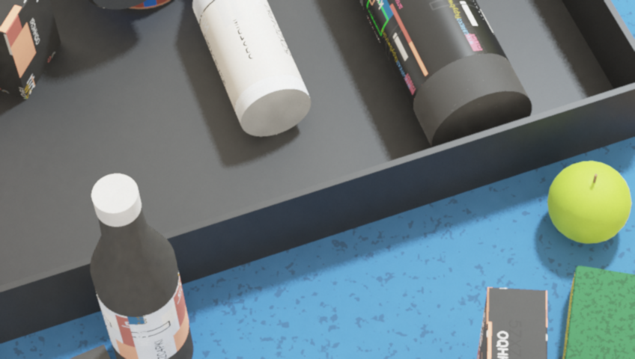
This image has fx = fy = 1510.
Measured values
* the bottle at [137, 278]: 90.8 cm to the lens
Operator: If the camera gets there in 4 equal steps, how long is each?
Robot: 22.7 cm
